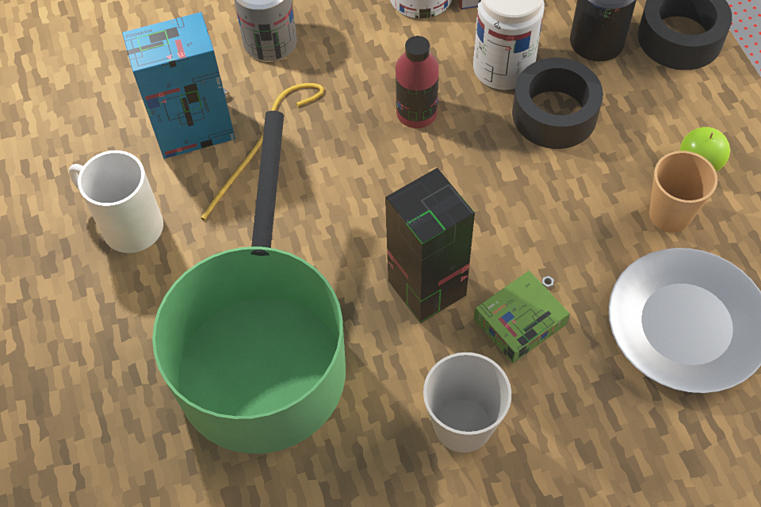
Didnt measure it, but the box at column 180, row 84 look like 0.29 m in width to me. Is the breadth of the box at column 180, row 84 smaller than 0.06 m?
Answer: no
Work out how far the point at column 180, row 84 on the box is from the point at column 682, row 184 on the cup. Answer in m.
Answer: 0.62 m
